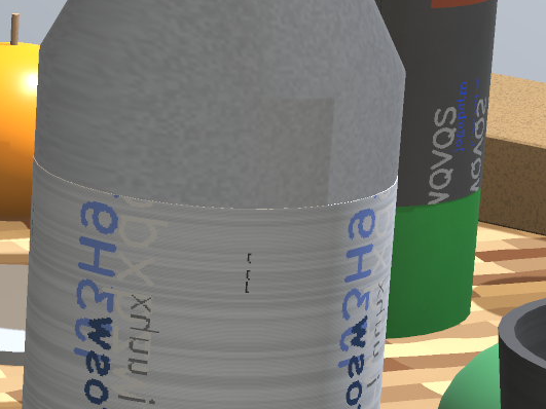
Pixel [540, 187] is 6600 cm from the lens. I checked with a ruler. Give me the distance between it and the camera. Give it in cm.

That 6600 cm doesn't fit this picture. I'd estimate 102.9 cm.

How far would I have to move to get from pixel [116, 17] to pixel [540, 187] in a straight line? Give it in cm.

49.6 cm

